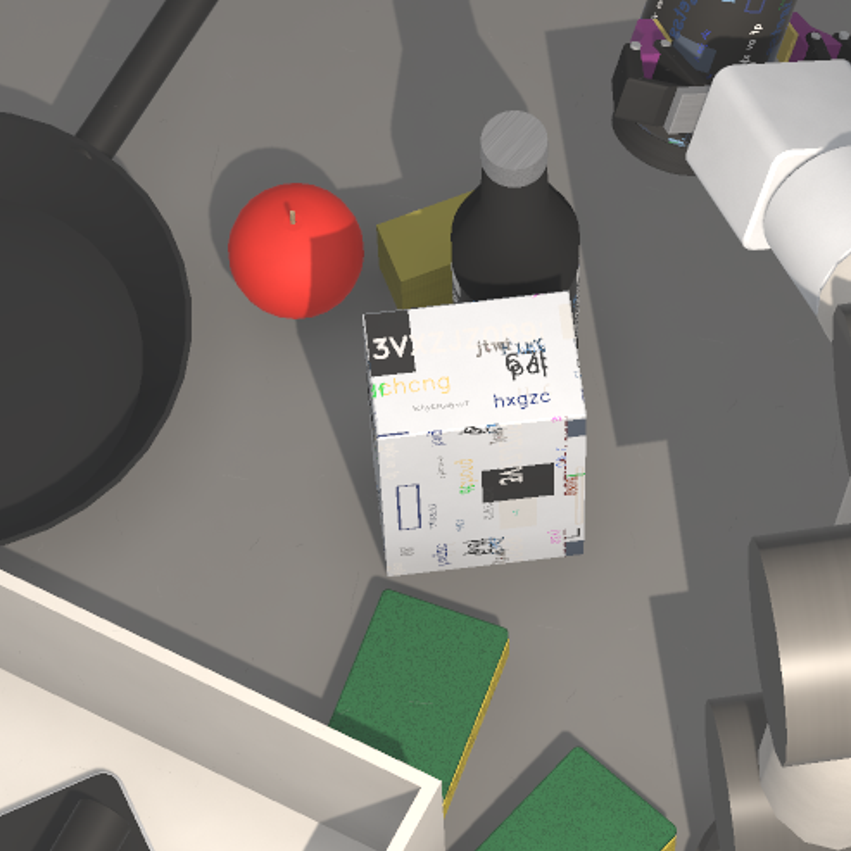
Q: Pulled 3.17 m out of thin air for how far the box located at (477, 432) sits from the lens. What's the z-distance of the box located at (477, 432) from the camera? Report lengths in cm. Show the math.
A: Real span ≈ 9.7 cm
Edge pixels: (373, 445), (586, 421)
Span in the image = √((586 - 373)² + (445 - 421)²) = 214 px
Focal length ≈ 4990 px
Distance from the camera = focal length · real span / span in the image = 4990 · 9.7 / 214 = 226.2 cm
